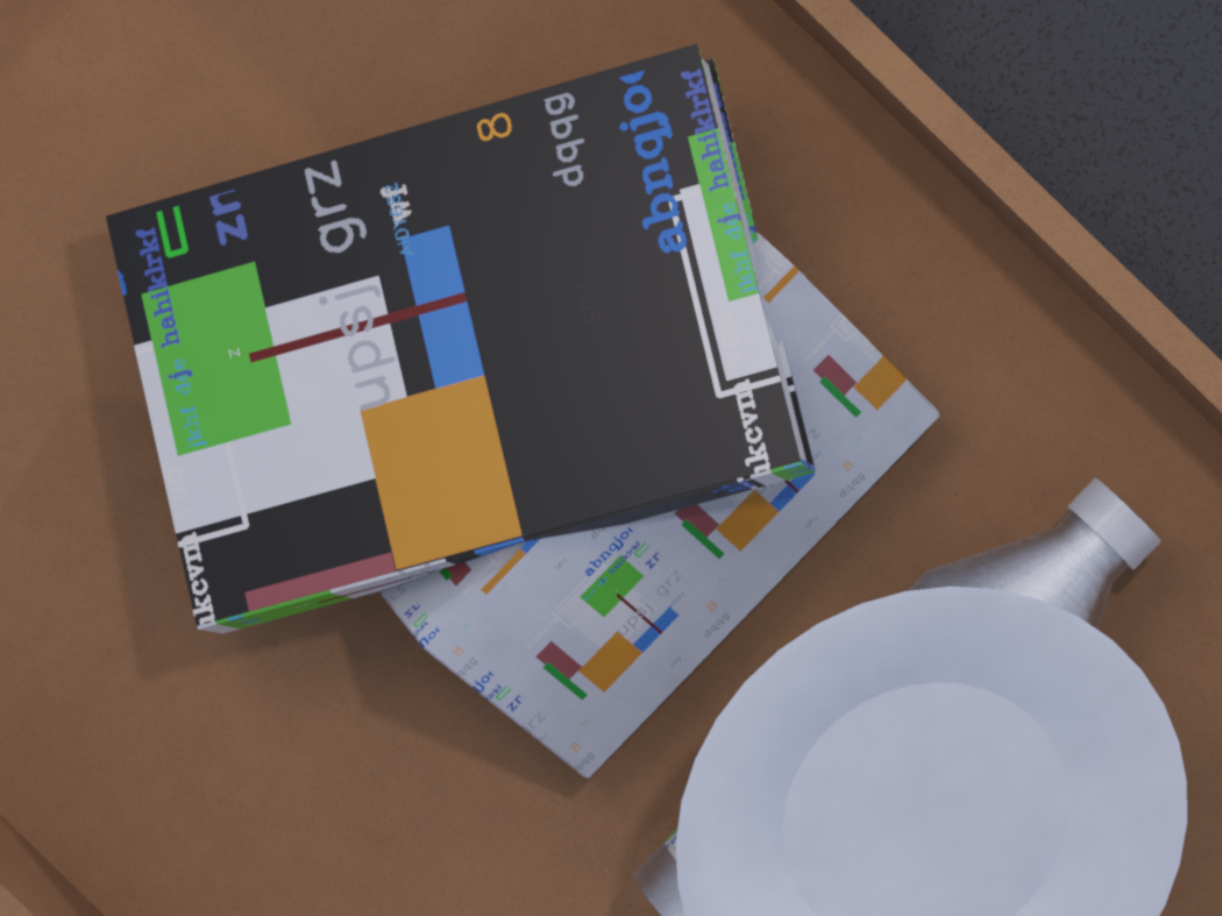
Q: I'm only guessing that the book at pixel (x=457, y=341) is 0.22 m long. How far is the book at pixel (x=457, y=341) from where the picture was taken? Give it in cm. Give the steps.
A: True size ≈ 20.1 cm
Edge pixels: (151, 422), (753, 258)
Size in pixels = √((753 − 151)² + (422 − 258)²) = 624 px
Focal length ≈ 3910 px
Distance = focal length × true size ÷ size in pixels = 3910 × 20.1 ÷ 624 = 125.9 cm
